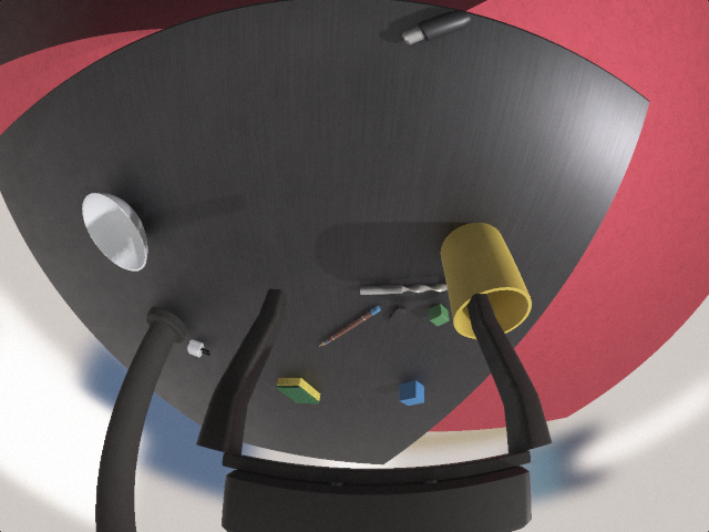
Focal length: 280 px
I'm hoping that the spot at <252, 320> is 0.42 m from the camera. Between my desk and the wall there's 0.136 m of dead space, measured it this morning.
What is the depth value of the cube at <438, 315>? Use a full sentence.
The scene depth at the cube at <438, 315> is 0.312 m.
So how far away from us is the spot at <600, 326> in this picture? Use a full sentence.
The scene depth at the spot at <600, 326> is 1.806 m.
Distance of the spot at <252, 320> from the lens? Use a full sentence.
The camera sees the spot at <252, 320> at a depth of 0.388 m.
